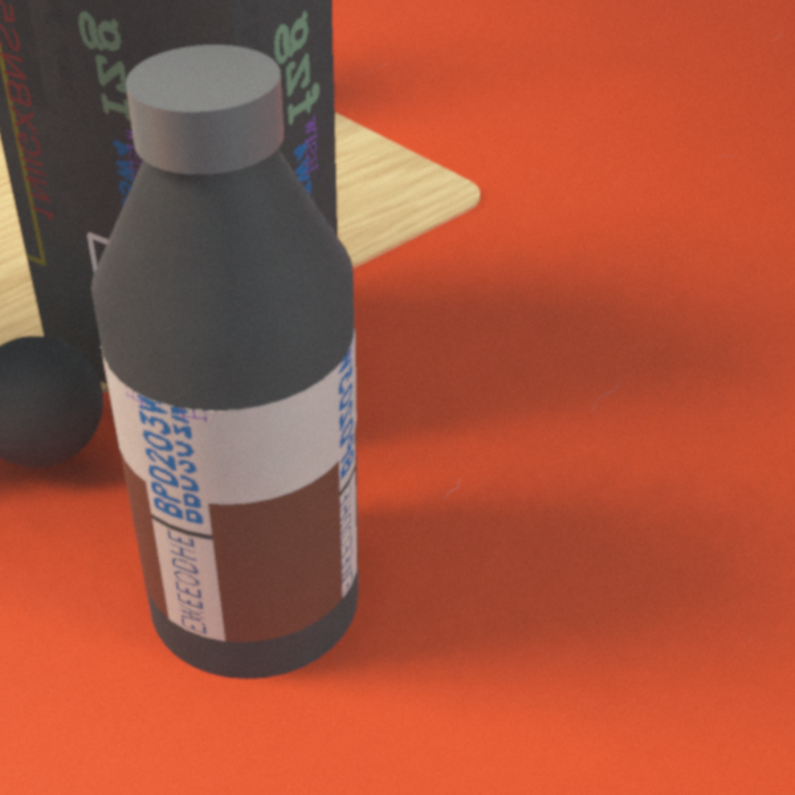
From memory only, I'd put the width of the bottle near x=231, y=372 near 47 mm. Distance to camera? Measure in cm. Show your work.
Physical size ≈ 5.4 cm
Edges: (105, 365), (354, 359)
Size in pixels = √((354 - 105)² + (365 - 359)²) = 249 px
Focal length ≈ 1200 px
Distance from the camera = focal length × physical size / size in pixels = 1200 × 5.4 / 249 = 26.0 cm
